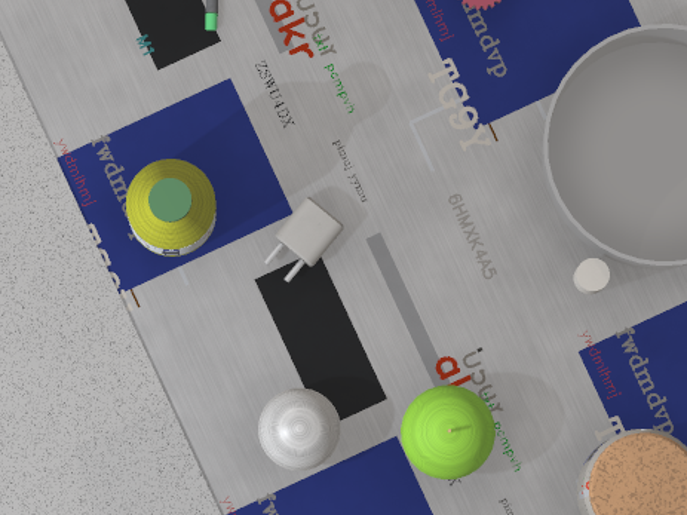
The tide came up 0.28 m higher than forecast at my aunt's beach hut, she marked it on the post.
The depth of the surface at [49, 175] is 5.85 m.
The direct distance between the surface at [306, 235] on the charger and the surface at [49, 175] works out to 0.74 m.
